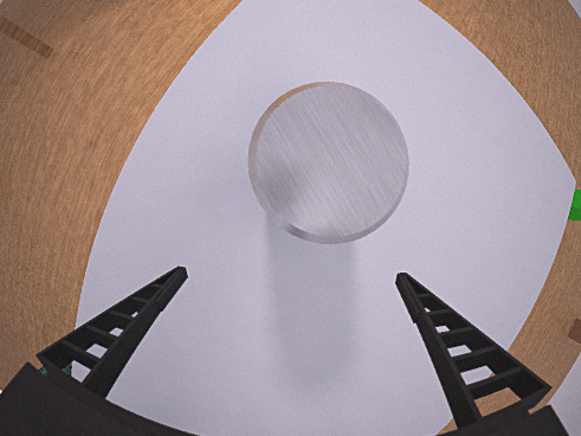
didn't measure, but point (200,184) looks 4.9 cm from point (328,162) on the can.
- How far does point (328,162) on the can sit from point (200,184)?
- roughly 14.3 cm
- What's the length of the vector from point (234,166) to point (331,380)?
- roughly 24.2 cm
